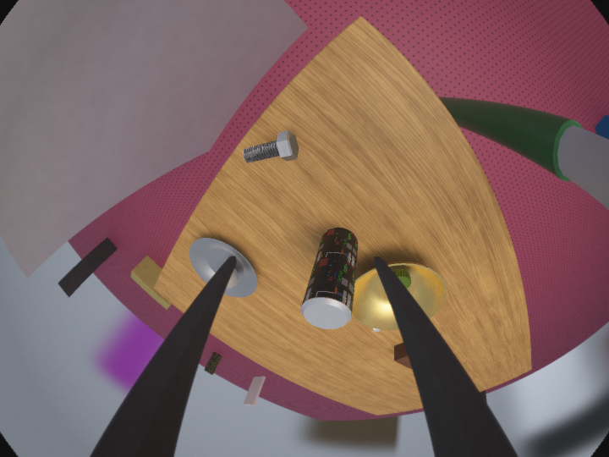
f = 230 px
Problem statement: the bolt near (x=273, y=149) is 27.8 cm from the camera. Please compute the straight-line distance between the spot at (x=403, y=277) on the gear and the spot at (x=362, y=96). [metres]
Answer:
0.28 meters.
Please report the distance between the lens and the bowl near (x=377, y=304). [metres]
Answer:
0.411 meters.
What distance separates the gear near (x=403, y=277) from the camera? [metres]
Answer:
0.348 meters.
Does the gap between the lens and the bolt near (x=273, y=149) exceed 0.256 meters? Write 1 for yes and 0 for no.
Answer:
1
